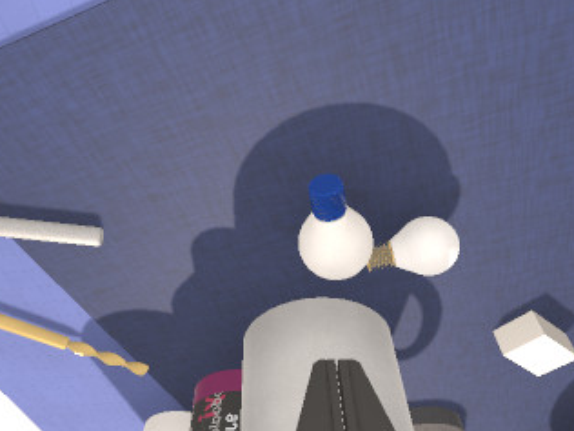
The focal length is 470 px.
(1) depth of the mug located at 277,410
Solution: roughly 21.1 centimeters
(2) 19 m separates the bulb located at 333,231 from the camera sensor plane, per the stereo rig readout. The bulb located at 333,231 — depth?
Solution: 19 m can't be right. It looks like about 18.6 centimeters.
